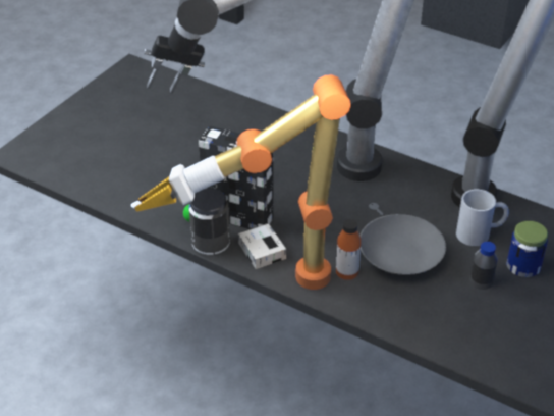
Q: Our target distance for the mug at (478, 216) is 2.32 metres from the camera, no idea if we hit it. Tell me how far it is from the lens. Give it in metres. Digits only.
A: 2.04
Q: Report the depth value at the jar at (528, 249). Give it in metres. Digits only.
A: 1.97
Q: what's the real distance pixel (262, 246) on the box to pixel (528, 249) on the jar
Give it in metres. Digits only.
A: 0.55
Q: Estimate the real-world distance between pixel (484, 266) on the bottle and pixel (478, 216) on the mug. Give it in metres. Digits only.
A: 0.13
